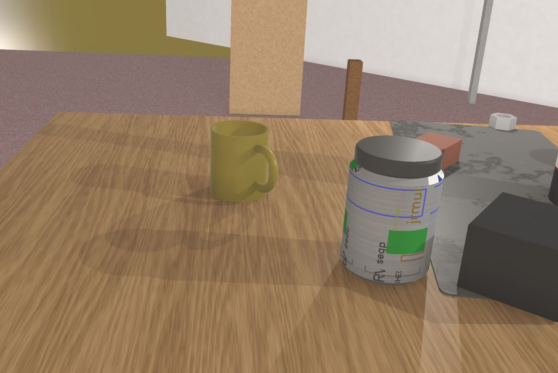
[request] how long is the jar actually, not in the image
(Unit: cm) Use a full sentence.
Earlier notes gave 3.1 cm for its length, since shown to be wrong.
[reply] The span of the jar along its longest direction is 13.4 cm.
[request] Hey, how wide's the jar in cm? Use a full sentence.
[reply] The jar measures 8 cm across.
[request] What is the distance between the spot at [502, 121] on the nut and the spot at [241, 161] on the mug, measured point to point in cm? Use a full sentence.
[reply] From the spot at [502, 121] on the nut to the spot at [241, 161] on the mug it is 56.7 cm.
